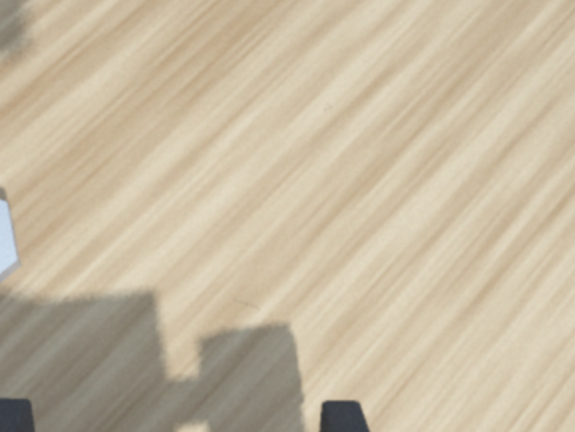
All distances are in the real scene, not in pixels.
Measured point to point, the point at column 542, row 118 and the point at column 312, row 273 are 9.7 cm apart.
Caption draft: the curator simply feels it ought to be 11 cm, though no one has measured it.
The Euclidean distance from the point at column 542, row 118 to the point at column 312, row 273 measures 9.7 cm.
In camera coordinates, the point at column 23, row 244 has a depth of 16.3 cm.
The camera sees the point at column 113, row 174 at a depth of 17.5 cm.
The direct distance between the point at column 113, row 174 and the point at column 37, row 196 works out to 2.2 cm.
